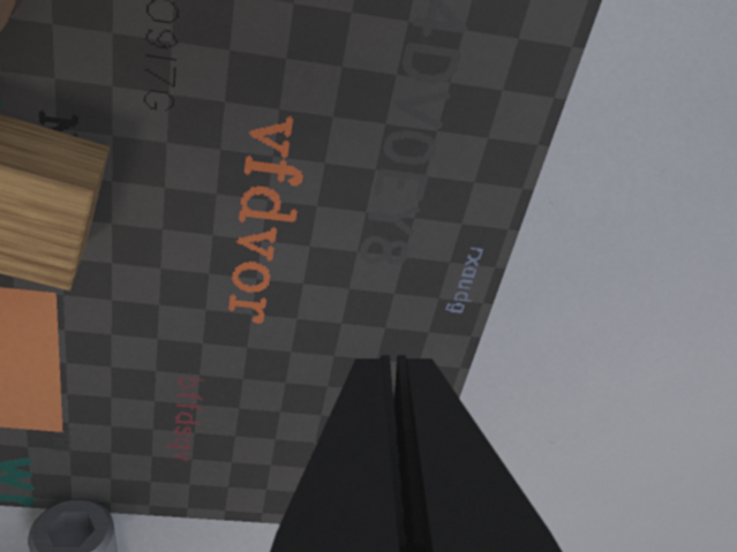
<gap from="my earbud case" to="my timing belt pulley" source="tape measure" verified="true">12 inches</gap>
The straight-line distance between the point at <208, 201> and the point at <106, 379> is 3 inches.
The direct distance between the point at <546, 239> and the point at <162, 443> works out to 6 inches.
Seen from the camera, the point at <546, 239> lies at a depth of 10 inches.
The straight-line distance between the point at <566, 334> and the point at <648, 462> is 3 inches.
